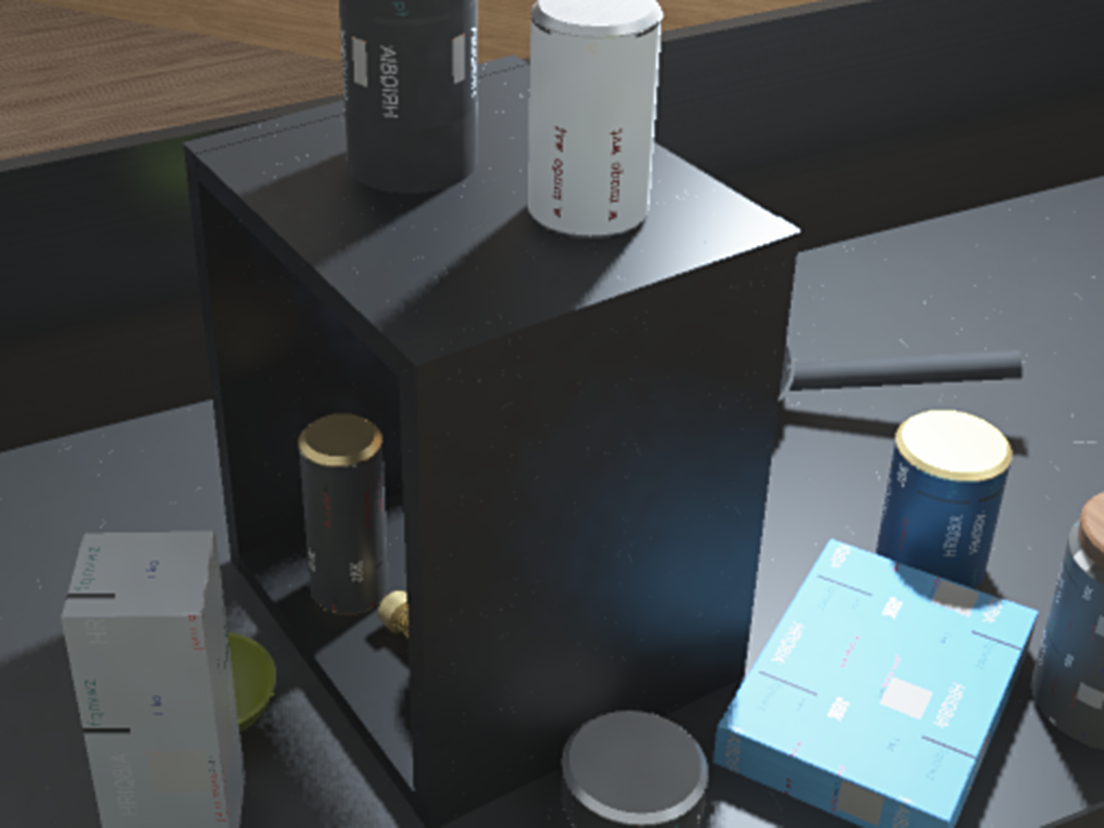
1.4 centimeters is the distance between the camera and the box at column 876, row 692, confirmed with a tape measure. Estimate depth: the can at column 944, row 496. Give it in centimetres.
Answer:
103.4 centimeters.
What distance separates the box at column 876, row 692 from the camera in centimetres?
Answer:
1.4 centimeters can't be right. It looks like about 96.7 centimeters.
